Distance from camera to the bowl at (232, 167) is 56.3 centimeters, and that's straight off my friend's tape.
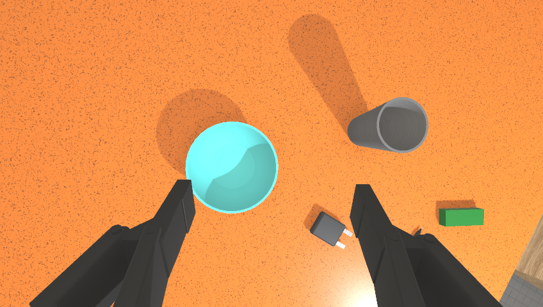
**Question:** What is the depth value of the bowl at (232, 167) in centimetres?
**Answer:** 56.3 centimeters.

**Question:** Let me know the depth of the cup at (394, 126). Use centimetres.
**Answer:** 54.8 centimeters.

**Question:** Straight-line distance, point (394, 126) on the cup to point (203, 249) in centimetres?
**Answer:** 42.3 centimeters.

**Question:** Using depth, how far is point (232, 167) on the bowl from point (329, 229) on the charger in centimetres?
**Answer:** 22.5 centimeters.

